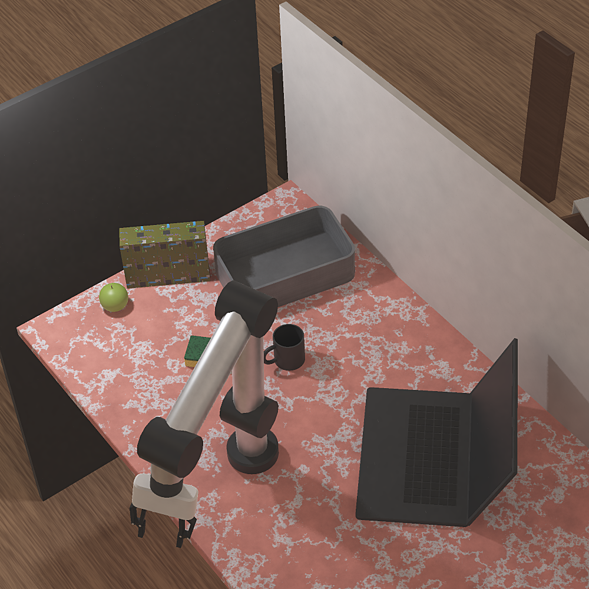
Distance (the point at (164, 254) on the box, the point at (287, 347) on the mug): 0.41 metres
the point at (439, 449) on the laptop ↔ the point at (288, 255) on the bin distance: 0.69 metres
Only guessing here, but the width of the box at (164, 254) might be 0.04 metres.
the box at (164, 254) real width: 0.2 metres
